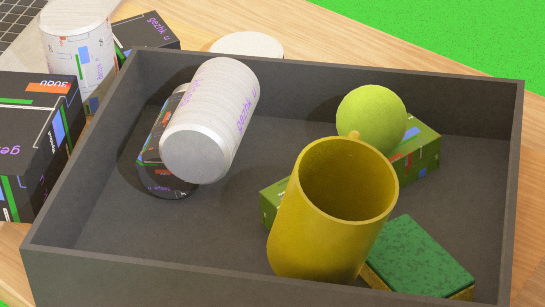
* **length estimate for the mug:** 120 millimeters
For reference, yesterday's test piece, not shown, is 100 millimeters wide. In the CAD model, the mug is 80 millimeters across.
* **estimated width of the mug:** 80 millimeters
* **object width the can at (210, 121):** 64 millimeters
